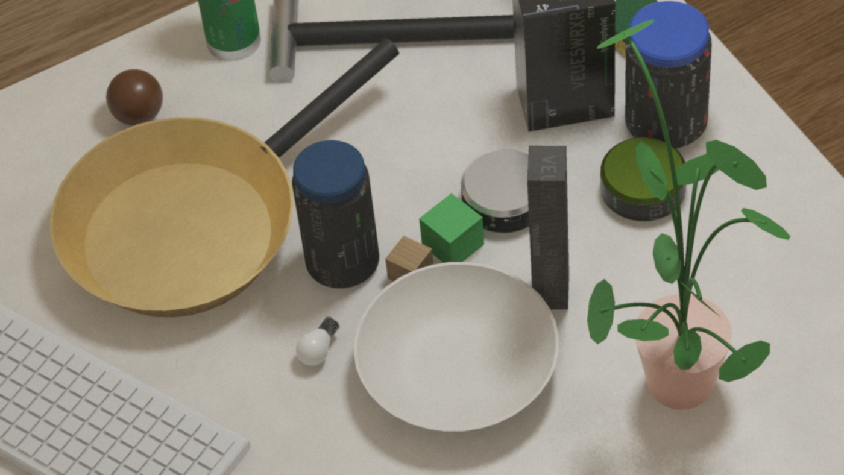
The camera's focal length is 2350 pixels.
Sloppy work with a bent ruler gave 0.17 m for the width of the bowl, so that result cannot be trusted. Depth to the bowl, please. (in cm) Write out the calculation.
Physical span ≈ 19.1 cm
Edge pixels: (354, 346), (558, 346)
Span in pixels = 558 - 354 = 204 px
Depth = focal length × physical span / span in pixels = 2350 × 19.1 / 204 = 220.0 cm
